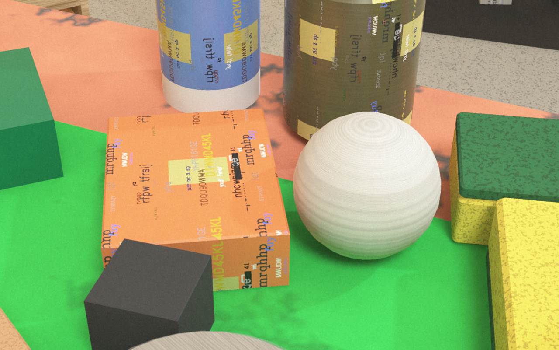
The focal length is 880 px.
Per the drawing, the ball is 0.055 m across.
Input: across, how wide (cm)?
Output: 5.5 centimetres
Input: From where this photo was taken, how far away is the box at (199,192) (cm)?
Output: ~34 centimetres
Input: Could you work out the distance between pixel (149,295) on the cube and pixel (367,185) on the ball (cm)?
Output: ~8.6 centimetres
